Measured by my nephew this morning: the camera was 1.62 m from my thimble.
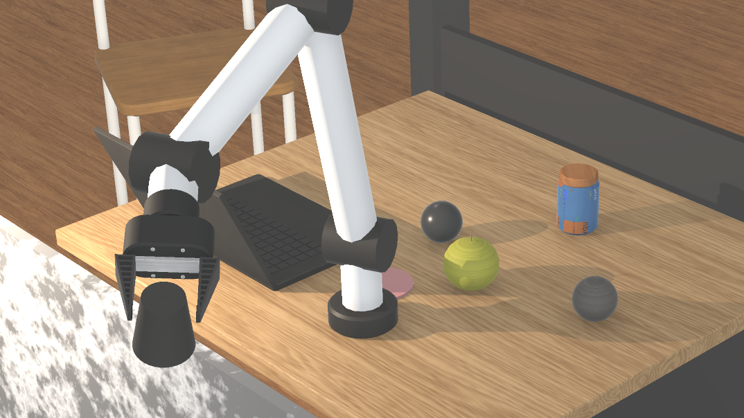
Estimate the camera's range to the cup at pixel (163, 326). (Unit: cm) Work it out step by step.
Real size ~ 9.7 cm
Edges: (163, 282), (163, 367)
Size in pixels = 367 - 282 = 85 px
Focal length ~ 1700 px
Depth = focal length * real size / size in pixels = 1700 * 9.7 / 85 = 194.0 cm
